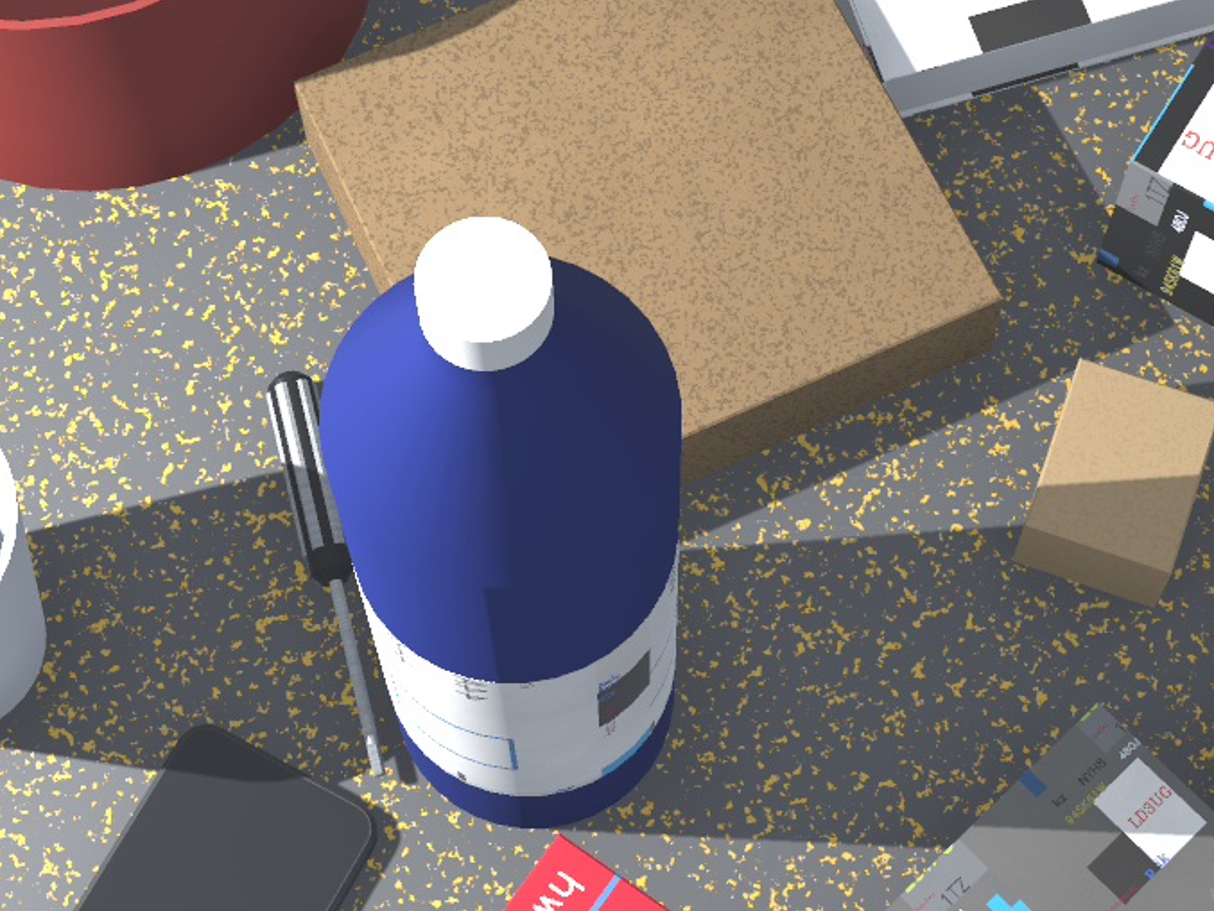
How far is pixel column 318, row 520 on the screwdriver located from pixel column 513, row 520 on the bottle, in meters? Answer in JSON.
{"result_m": 0.261}
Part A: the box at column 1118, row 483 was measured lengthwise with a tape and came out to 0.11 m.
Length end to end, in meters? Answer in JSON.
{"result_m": 0.11}
